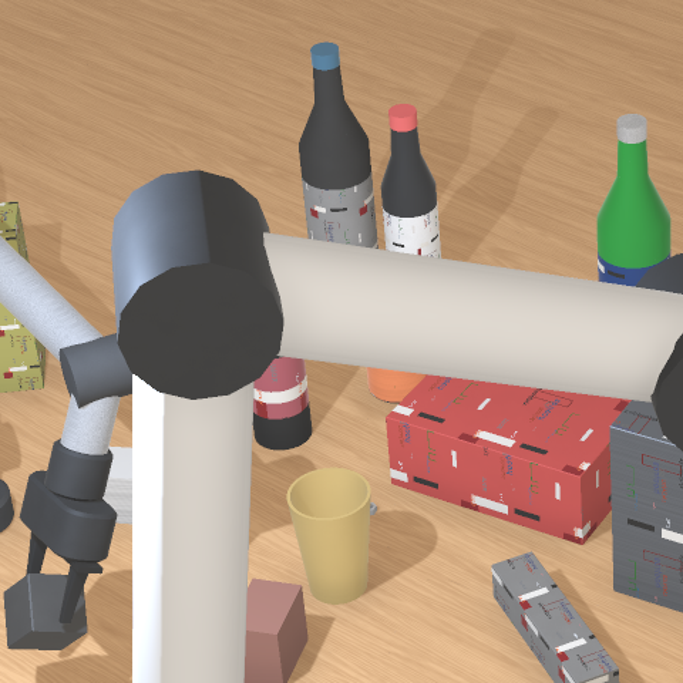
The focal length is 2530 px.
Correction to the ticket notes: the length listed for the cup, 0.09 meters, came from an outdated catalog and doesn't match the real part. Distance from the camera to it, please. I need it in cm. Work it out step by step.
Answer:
True size ≈ 12.8 cm
Edges: (329, 468), (329, 604)
Size in pixels = 604 − 468 = 136 px
Depth = focal length × true size / size in pixels = 2530 × 12.8 / 136 = 238.1 cm
